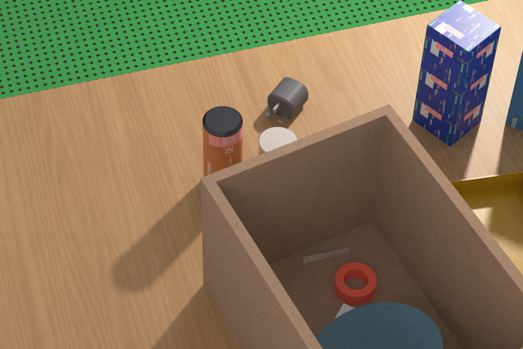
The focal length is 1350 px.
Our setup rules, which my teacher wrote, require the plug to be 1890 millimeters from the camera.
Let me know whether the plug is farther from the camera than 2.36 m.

No

